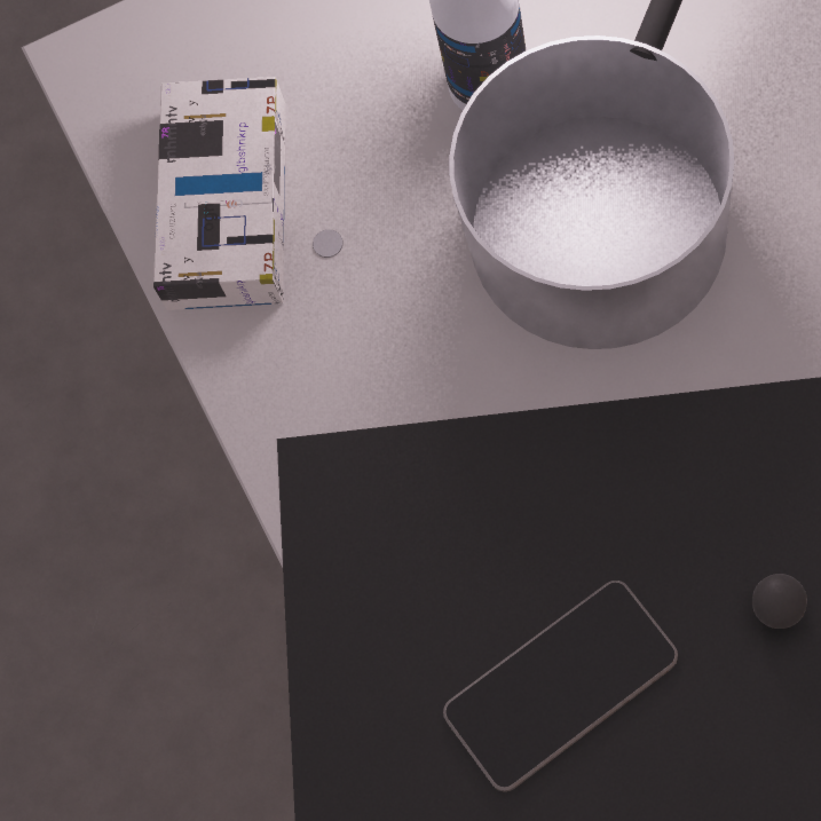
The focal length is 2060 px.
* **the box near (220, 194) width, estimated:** 0.3 feet
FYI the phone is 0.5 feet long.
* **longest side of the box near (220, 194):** 0.6 feet
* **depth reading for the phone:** 4.6 feet
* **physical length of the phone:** 0.5 feet
